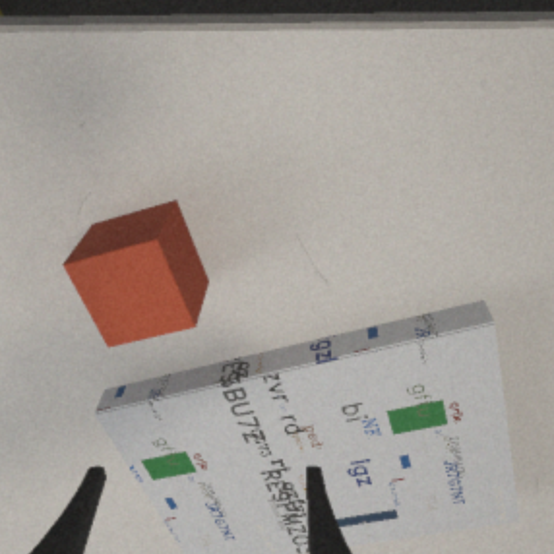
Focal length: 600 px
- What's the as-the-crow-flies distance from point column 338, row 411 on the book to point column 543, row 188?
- 12.6 cm.
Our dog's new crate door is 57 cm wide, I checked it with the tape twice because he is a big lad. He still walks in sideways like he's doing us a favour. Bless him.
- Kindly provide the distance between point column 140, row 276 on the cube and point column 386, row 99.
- 11 cm.
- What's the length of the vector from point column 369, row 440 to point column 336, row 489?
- 3.8 cm.
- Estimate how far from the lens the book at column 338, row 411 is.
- 27.7 cm.
